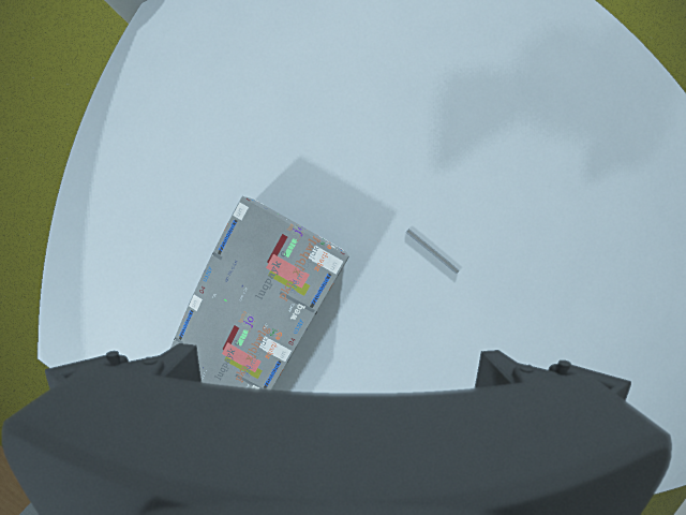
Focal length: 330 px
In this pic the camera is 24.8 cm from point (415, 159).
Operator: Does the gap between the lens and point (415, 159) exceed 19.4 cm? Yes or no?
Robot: Yes.
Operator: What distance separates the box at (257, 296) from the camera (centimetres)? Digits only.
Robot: 21.4
